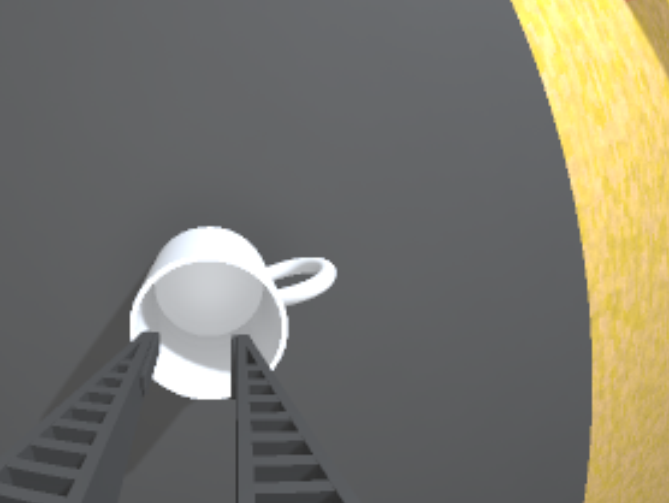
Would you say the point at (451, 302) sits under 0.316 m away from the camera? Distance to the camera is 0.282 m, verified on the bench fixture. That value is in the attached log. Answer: yes
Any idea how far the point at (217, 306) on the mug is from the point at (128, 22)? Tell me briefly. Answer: 0.166 m
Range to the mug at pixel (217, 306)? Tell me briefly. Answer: Depth: 0.236 m.
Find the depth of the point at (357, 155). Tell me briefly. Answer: The depth is 0.244 m.
